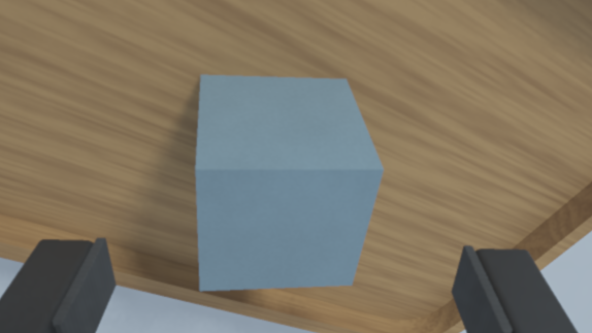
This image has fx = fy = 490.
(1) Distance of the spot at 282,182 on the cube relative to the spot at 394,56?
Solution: 5 centimeters
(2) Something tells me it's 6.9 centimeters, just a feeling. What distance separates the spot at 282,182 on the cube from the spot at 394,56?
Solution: 5 centimeters
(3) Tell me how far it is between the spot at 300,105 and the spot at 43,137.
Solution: 6.8 centimeters
